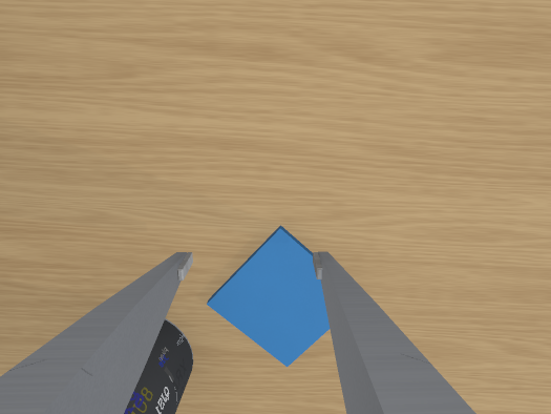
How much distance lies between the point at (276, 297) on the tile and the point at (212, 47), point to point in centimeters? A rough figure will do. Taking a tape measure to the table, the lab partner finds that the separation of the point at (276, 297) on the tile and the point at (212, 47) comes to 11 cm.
11

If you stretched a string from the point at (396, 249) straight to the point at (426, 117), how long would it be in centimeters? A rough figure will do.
6

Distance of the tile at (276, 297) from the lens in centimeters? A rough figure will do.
15

